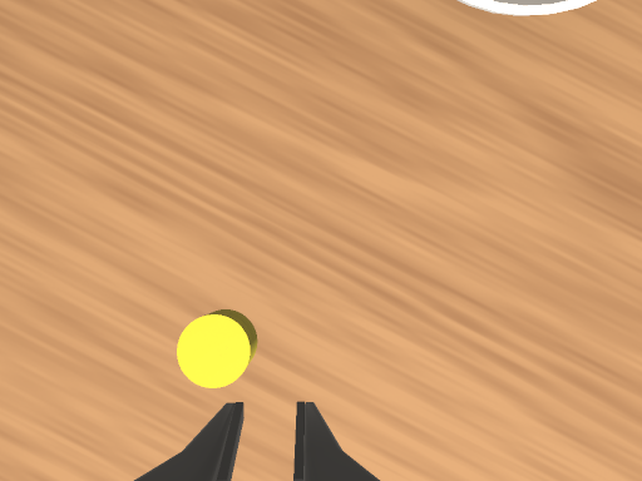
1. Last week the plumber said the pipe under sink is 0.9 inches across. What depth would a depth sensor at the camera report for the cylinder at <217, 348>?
About 5.8 inches
